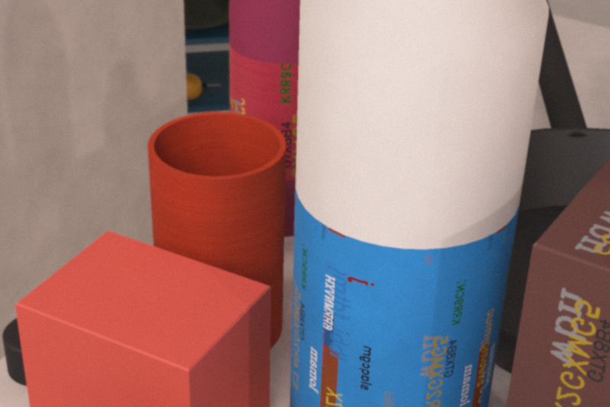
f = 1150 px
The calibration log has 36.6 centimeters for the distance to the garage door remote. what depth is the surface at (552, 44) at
80.2 centimeters.
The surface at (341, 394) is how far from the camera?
46.3 centimeters or so.
